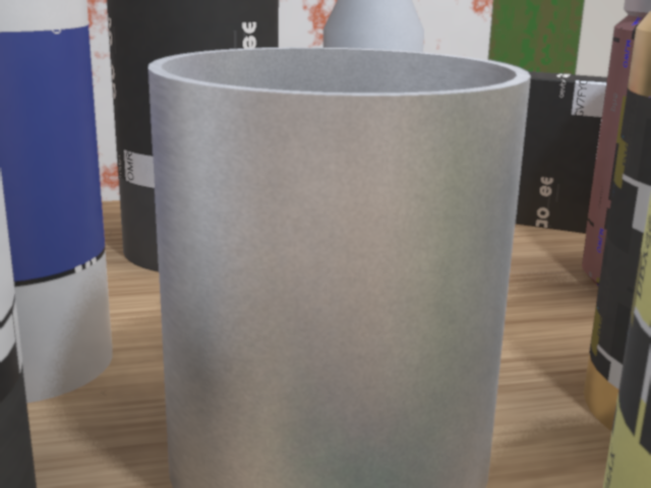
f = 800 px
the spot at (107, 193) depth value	80.9cm
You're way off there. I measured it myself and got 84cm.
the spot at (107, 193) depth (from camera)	84cm
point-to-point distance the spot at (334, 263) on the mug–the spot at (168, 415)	7.8cm
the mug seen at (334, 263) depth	17.1cm
